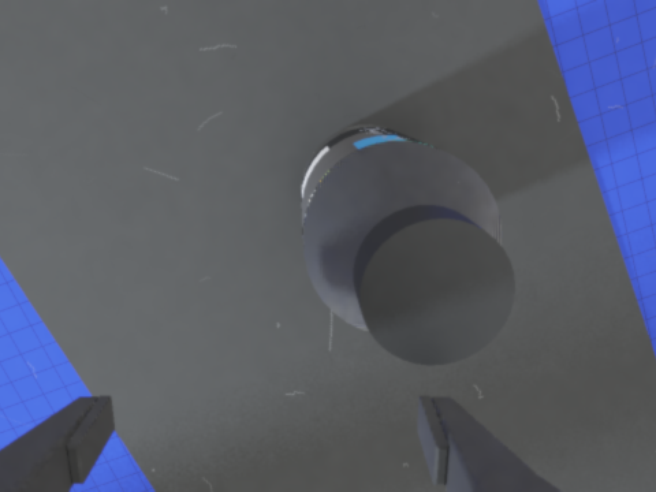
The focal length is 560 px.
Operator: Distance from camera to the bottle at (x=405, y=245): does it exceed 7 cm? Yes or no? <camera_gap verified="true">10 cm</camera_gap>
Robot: yes
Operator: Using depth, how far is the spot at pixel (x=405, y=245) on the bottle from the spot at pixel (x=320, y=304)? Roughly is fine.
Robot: approximately 13 cm
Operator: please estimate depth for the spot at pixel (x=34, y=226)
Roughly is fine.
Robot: approximately 21 cm
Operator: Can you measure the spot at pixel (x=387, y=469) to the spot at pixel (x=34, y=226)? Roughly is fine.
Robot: approximately 18 cm
